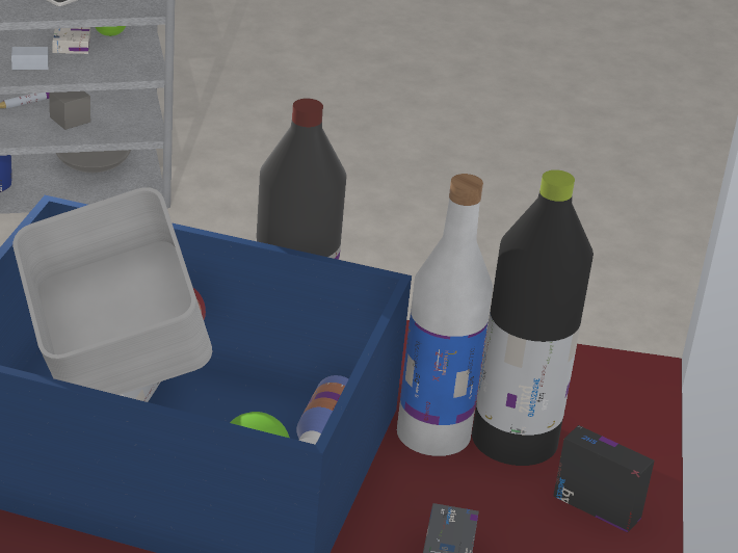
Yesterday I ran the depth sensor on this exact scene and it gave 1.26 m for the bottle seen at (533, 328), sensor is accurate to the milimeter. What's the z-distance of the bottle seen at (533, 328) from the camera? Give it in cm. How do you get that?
Distance = 126.0 cm (as stated)
No estimate is needed, so the answer is 126.0 cm.
